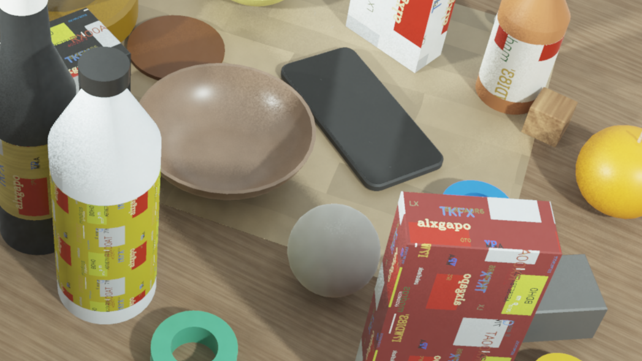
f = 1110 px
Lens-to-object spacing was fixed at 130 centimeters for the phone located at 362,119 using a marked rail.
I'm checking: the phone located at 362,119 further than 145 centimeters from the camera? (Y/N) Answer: N
